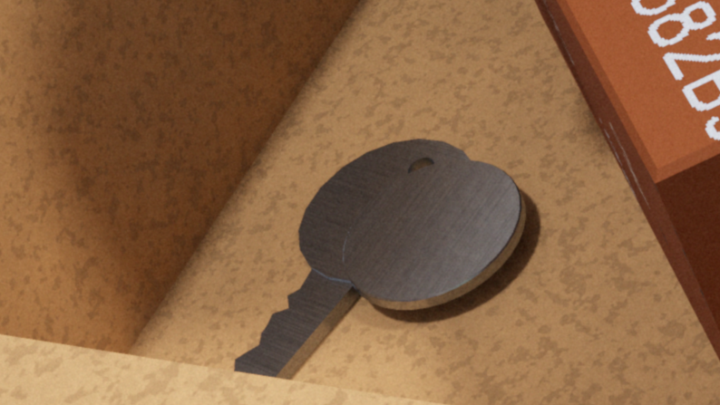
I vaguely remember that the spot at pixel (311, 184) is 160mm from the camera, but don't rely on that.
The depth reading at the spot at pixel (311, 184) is 290mm.
